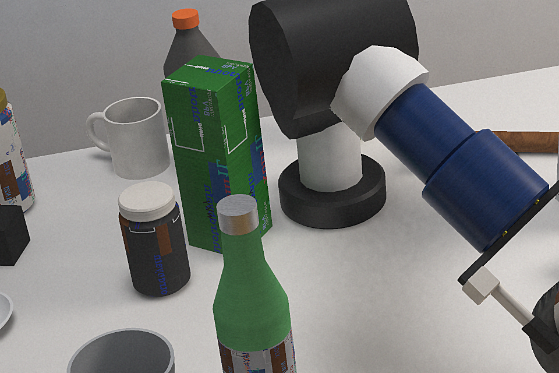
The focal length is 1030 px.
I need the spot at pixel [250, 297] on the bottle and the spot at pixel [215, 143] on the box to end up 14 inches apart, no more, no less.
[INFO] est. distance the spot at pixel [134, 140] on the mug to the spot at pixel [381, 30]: 21 inches
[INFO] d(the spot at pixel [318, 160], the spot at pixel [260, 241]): 14 inches
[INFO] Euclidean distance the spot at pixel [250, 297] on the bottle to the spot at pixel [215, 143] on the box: 11 inches
